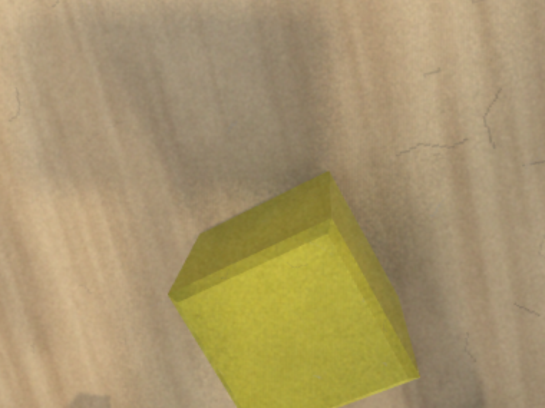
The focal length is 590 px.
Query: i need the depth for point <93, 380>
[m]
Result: 0.133 metres.
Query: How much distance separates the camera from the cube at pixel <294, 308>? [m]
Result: 0.091 metres.
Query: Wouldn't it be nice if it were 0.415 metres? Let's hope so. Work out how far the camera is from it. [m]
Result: 0.091 metres.
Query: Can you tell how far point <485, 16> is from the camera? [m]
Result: 0.102 metres.
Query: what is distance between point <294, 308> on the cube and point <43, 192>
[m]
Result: 0.061 metres.
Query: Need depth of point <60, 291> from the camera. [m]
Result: 0.126 metres.
